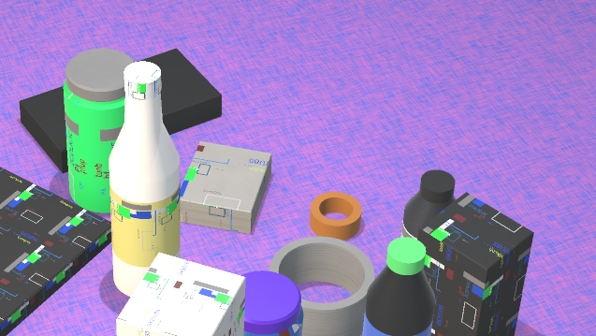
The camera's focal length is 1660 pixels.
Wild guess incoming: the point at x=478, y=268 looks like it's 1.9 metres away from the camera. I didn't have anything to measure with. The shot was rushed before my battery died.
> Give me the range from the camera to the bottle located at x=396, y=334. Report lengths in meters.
About 1.318 metres
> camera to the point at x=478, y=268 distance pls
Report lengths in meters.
About 1.356 metres
